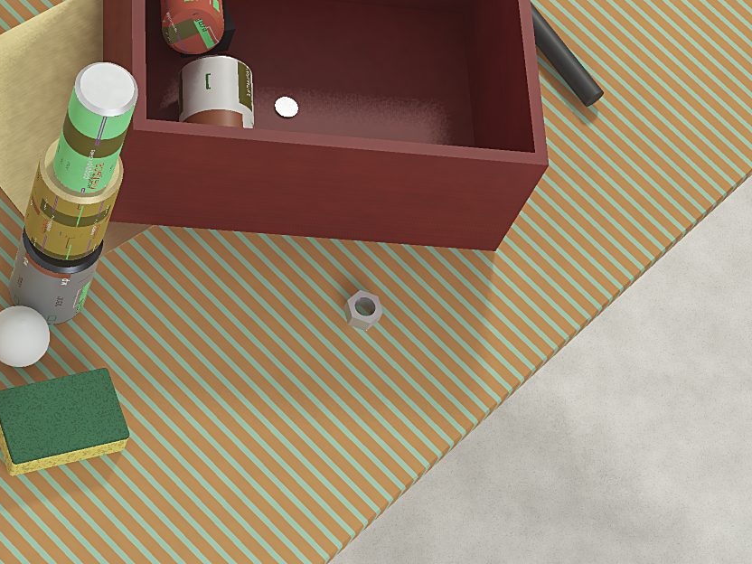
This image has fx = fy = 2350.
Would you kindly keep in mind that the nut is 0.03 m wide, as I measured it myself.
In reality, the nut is 0.03 m wide.
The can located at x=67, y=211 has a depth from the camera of 1.55 m.
